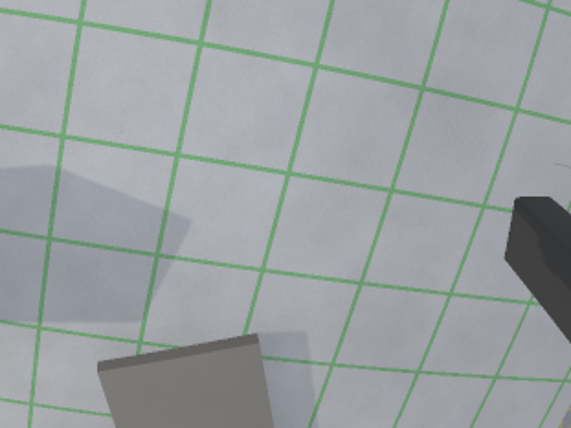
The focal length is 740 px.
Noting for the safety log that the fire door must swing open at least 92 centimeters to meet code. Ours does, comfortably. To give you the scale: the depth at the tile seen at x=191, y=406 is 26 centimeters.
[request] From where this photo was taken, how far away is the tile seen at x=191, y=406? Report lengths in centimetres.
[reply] It's 26 centimeters away.
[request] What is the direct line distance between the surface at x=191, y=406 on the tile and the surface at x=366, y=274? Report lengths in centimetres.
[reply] It comes to 8 centimeters.
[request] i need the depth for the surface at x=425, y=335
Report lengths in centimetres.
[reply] 27 centimeters.
